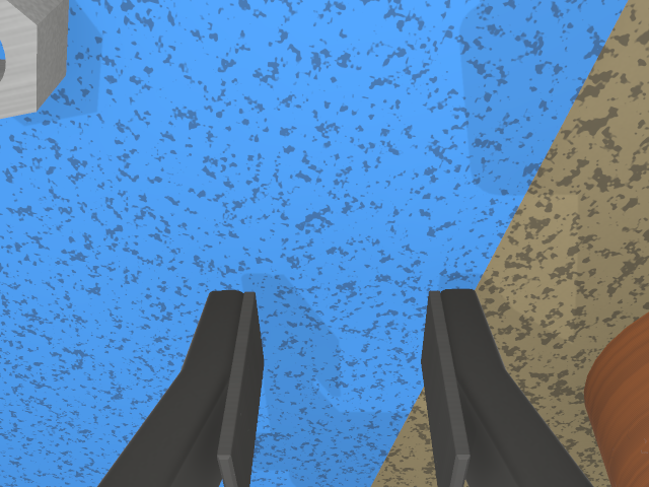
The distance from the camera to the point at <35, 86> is 9.7 cm.
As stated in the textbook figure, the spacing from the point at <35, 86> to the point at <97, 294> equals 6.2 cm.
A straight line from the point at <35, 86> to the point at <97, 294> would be 6.2 cm long.
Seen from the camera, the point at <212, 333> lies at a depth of 11.6 cm.
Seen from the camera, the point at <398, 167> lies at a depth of 12 cm.
